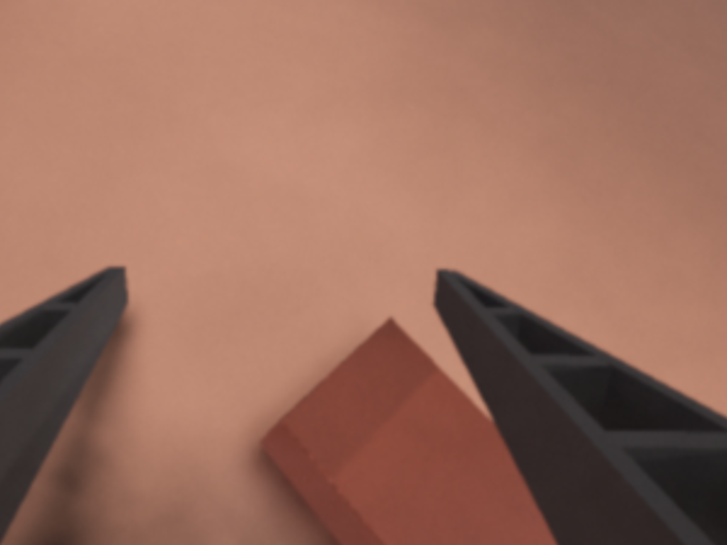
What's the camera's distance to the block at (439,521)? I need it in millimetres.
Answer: 105 mm
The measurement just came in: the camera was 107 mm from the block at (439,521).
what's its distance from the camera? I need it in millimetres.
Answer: 107 mm
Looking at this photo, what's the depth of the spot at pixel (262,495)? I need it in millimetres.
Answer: 124 mm
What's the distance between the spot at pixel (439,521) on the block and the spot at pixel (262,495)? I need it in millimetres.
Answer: 42 mm
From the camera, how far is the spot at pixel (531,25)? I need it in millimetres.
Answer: 248 mm
